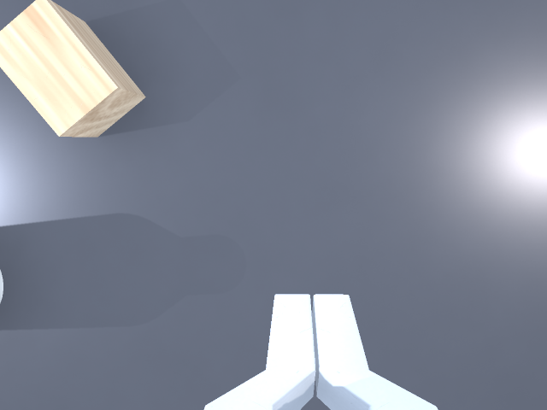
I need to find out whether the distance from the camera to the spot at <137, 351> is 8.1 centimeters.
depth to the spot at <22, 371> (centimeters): 29
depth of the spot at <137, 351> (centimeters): 28.9
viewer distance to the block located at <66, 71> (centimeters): 21.7
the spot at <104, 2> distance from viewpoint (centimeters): 26.1
